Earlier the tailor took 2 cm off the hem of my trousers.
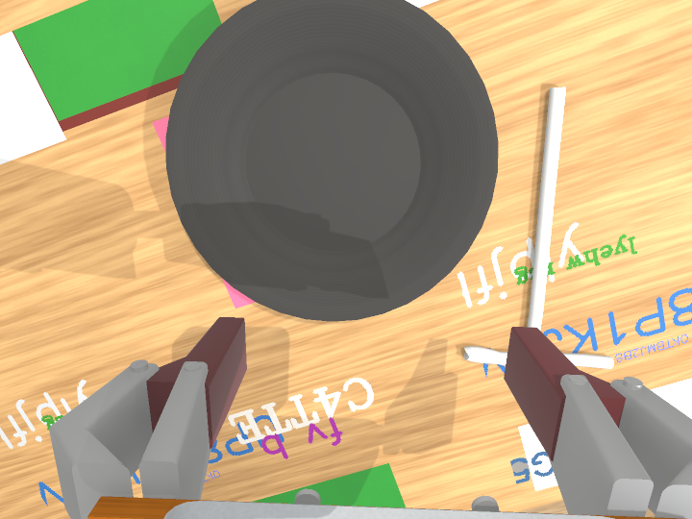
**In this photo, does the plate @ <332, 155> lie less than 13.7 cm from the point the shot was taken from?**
No.

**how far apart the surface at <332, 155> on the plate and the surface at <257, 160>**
Approximately 3.5 cm.

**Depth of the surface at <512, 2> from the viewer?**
Approximately 19.6 cm.

